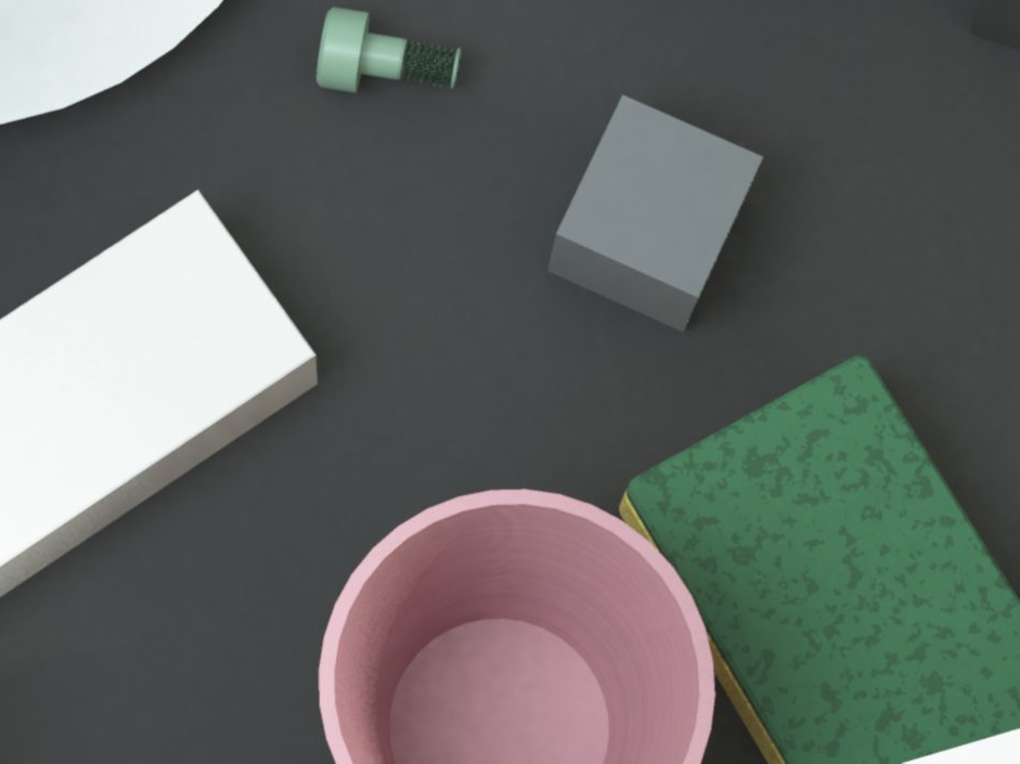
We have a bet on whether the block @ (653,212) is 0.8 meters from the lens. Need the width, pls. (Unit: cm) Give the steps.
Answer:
Distance from the camera ≈ 62.6 cm
Opposite edges: (582, 180), (723, 244)
Apparent span = √((723 − 582)² + (244 − 180)²) = 155 px
Focal length ≈ 2790 px
Real span = distance from the camera × apparent span / focal length = 62.6 × 155 / 2790 = 3.5 cm
